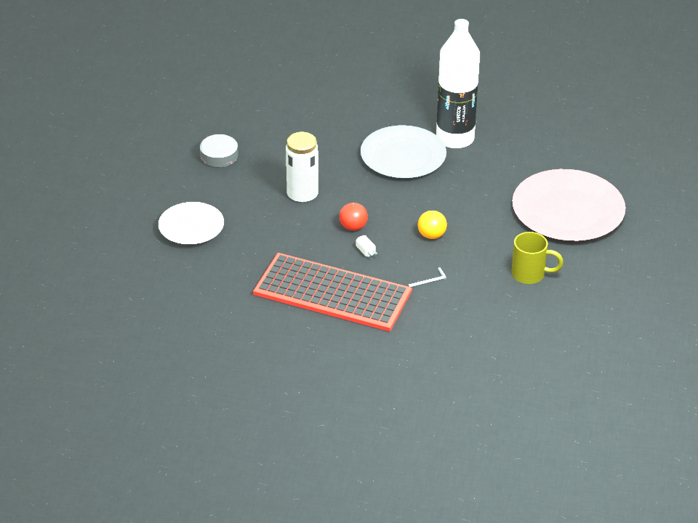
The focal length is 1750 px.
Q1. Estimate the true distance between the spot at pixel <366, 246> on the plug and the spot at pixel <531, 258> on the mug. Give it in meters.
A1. 0.35 m

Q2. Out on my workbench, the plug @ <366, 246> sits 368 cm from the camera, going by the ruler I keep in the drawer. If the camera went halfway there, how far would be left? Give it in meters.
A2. Going by the figure you gave, it's 1.84 m.

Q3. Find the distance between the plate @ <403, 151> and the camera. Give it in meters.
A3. That's 3.96 m.

